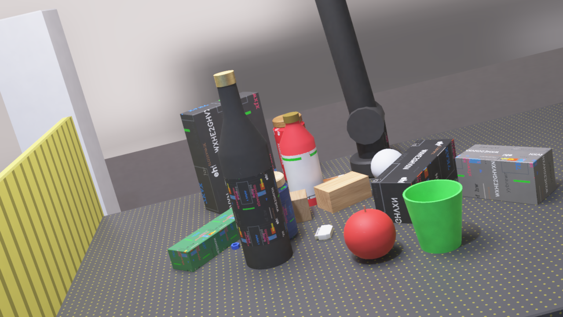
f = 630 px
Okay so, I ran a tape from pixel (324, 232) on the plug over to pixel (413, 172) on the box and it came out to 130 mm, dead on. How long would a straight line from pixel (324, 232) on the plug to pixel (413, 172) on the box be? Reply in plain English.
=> It's 130 mm, as stated.
